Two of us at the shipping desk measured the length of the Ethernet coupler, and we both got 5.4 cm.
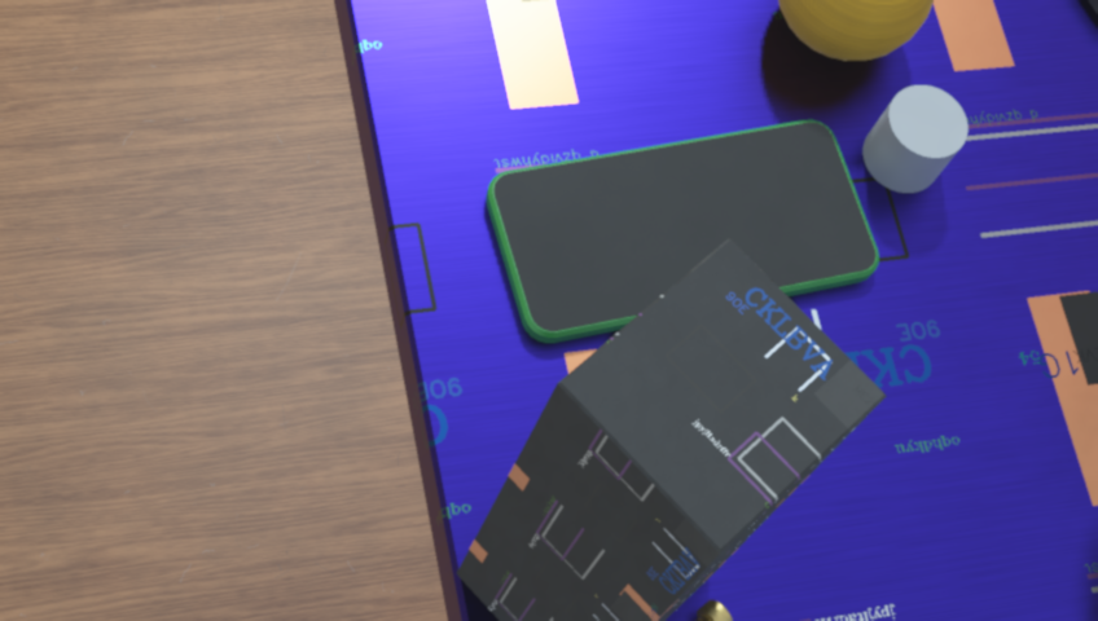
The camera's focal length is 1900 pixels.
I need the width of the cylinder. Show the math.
Depth ≈ 75.0 cm
Edges: (882, 116), (948, 162)
Size in the image = √((948 - 882)² + (162 - 116)²) = 80 px
Real size = depth · size in the image / focal length = 75.0 · 80 / 1900 = 3.2 cm
